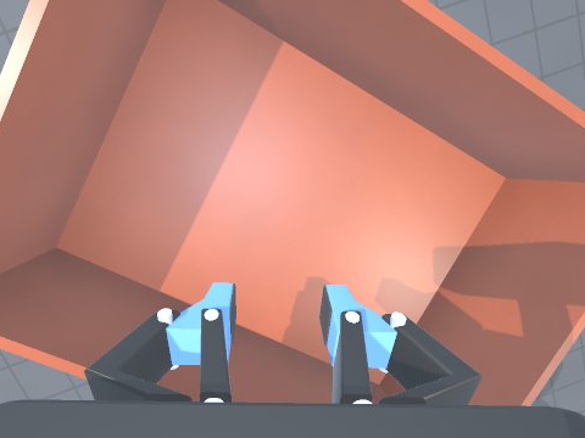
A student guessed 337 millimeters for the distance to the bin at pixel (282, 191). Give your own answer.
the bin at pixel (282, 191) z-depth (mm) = 181
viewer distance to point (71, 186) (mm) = 147
